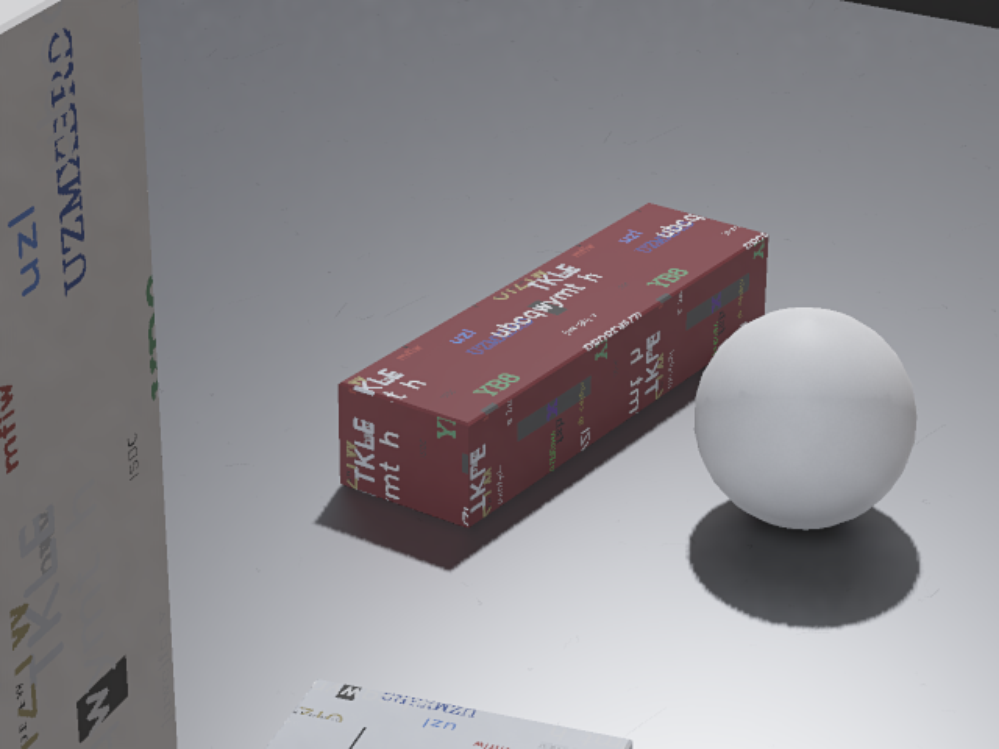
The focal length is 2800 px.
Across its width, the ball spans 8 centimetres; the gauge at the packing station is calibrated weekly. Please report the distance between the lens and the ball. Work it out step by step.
Real size = 8.0 cm (as stated)
Opposite edges: (695, 418), (915, 418)
Size in pixels = 915 − 695 = 220 px
Distance from the camera = focal length × real size ÷ size in pixels = 2800 × 8.0 ÷ 220 = 101.8 cm
